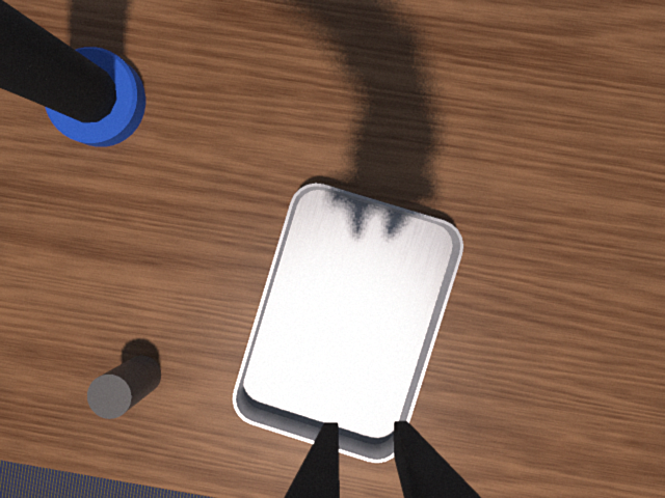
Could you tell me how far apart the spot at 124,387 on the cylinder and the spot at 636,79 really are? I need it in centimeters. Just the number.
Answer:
54
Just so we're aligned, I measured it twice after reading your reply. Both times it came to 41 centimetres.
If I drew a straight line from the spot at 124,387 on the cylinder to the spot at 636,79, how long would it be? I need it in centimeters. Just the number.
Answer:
41
